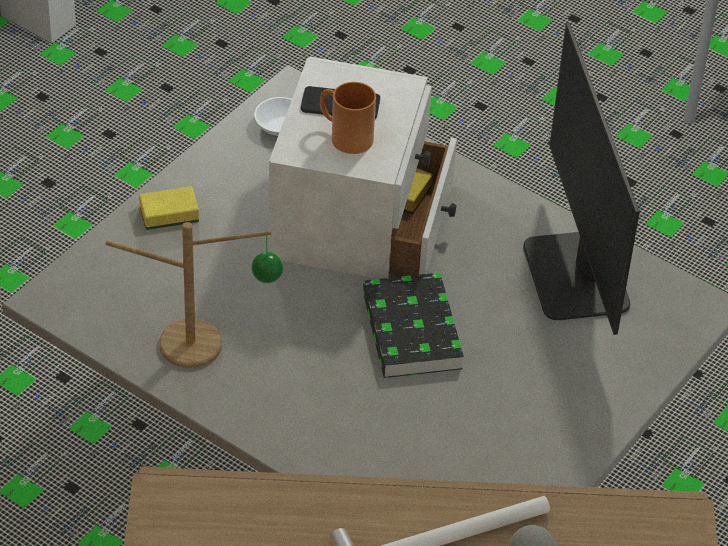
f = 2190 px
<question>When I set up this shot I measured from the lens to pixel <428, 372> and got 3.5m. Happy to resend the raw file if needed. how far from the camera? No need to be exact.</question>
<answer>3.5m</answer>
